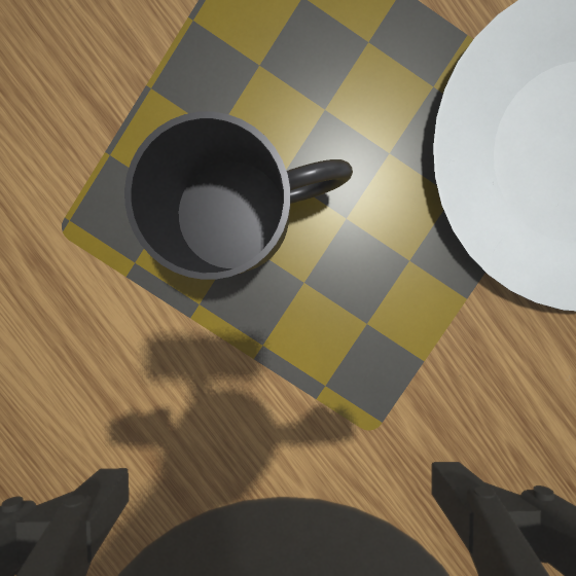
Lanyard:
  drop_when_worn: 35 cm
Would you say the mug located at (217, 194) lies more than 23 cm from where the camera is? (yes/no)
Yes
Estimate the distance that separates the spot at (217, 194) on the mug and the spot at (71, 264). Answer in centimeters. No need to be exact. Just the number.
11
